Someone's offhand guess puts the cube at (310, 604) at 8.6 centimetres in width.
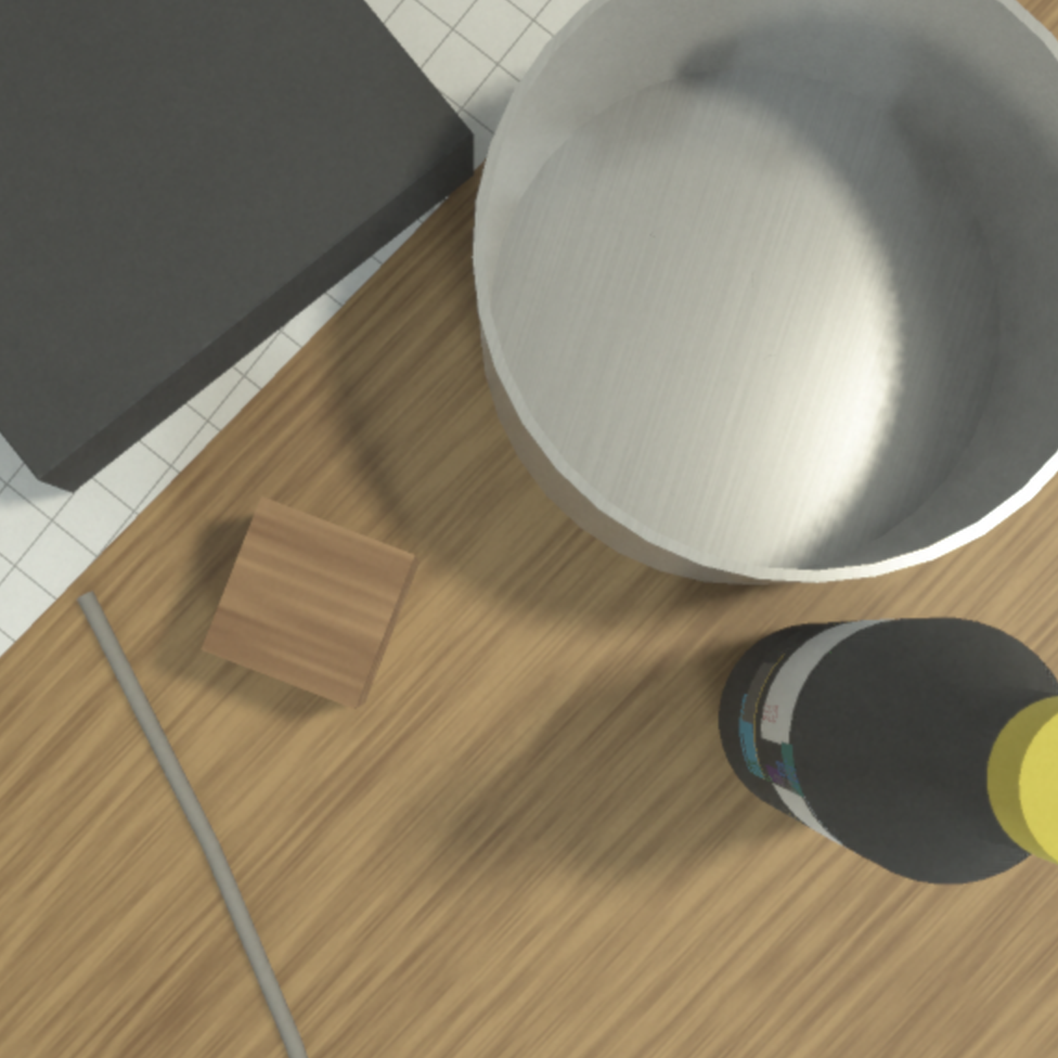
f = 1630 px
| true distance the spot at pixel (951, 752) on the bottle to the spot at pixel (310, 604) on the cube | 20.2 centimetres. |
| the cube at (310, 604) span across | 4.8 centimetres. |
